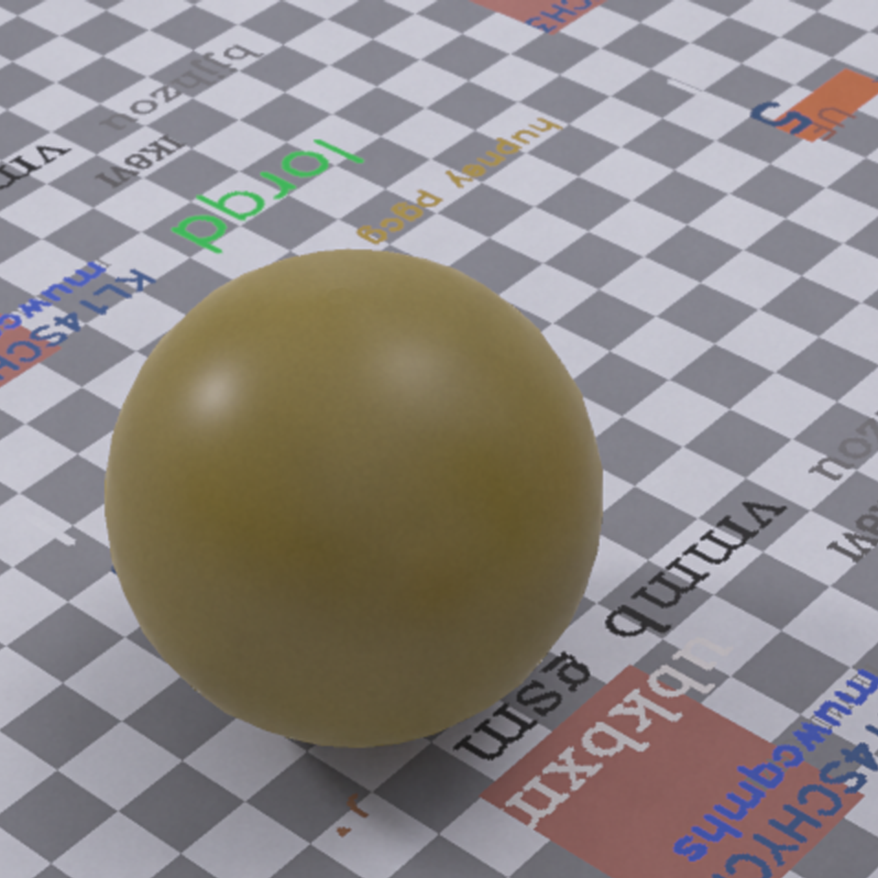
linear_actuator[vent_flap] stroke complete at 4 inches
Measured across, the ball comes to 2.8 inches.
